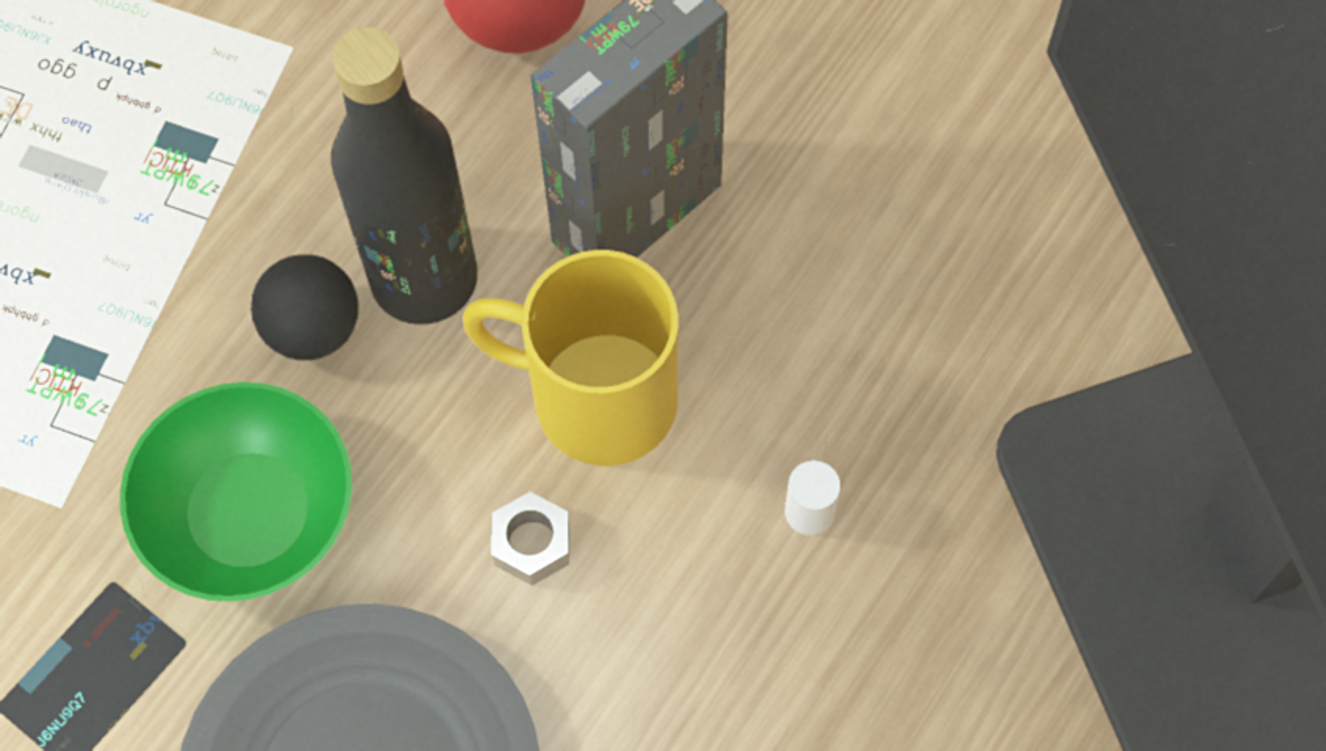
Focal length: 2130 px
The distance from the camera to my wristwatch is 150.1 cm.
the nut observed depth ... 110.2 cm.
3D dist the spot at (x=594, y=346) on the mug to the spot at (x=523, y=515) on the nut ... 10.5 cm.
